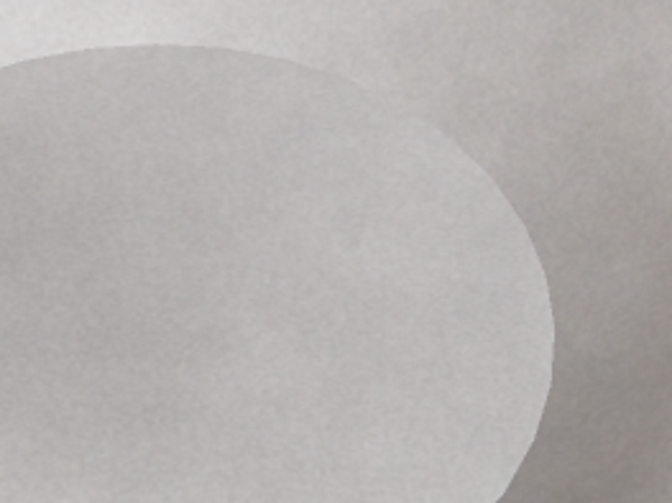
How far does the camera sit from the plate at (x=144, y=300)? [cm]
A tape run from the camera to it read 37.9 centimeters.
37.9 centimeters
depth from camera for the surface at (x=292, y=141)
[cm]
39.7 centimeters
